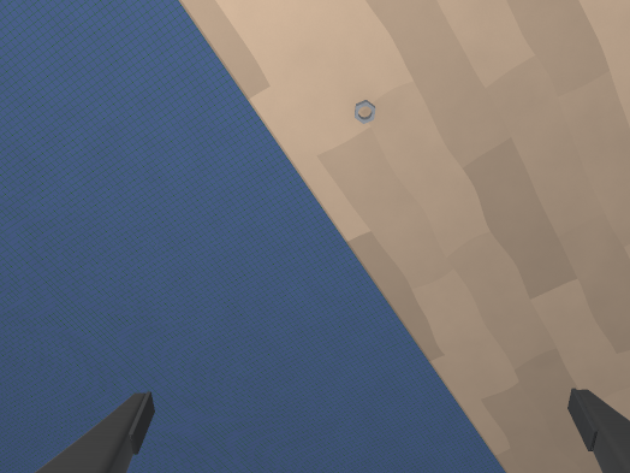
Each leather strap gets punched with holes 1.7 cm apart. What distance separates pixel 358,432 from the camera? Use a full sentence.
The z-distance from the camera to pixel 358,432 is 161.3 cm.

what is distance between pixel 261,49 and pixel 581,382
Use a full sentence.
The 3D distance between pixel 261,49 and pixel 581,382 comes to 37.3 cm.

